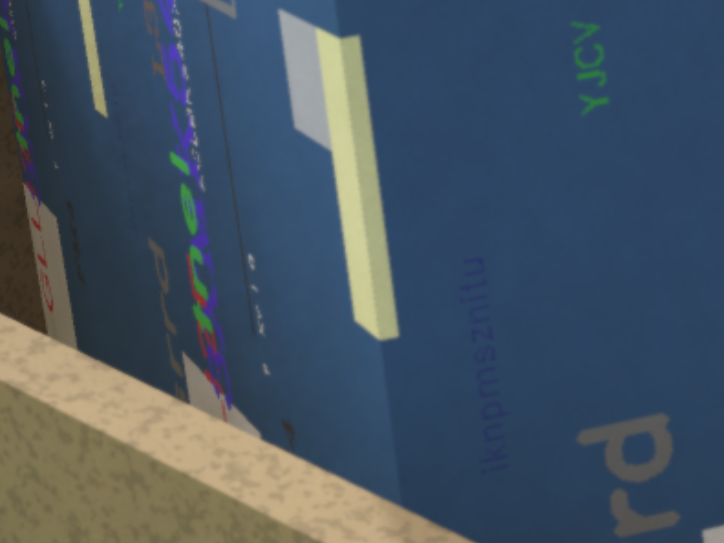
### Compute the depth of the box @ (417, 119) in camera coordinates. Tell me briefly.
Depth: 36.3 cm.

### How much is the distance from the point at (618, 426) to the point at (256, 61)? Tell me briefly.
Approximately 7.3 cm.

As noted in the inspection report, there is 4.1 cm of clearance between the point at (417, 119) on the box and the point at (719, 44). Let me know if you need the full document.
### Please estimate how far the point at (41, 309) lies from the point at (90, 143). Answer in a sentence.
I get 14.8 cm.

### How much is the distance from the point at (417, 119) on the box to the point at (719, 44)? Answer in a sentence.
I'll go with the given 4.1 cm.

